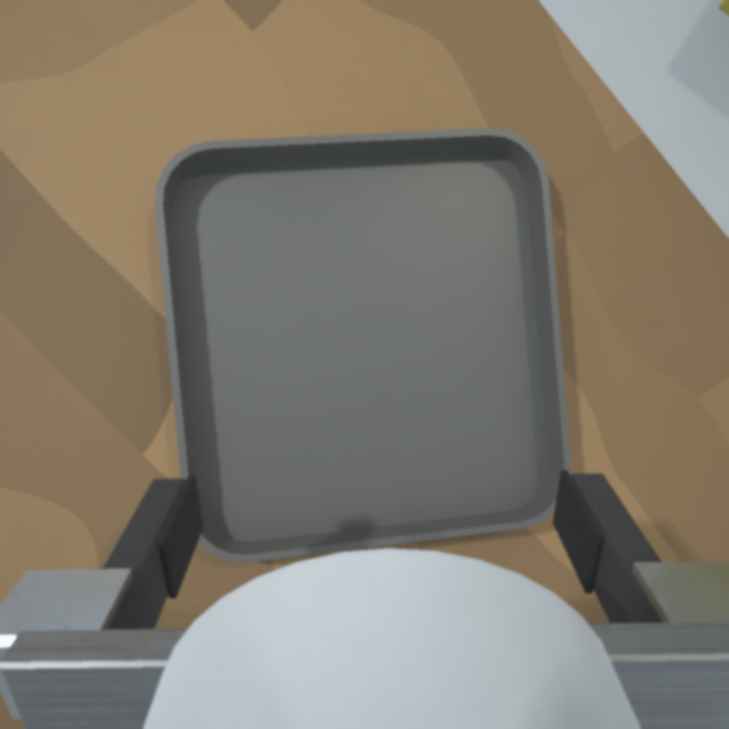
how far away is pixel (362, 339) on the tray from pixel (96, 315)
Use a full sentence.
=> From pixel (362, 339) on the tray to pixel (96, 315) it is 8.8 centimetres.
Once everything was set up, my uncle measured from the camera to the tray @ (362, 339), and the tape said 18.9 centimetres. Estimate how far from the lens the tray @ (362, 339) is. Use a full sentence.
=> Relative to the camera, the tray @ (362, 339) sits at a depth of 18.9 centimetres.
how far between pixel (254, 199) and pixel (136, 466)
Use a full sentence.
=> The straight-line distance between pixel (254, 199) and pixel (136, 466) is 9.7 centimetres.
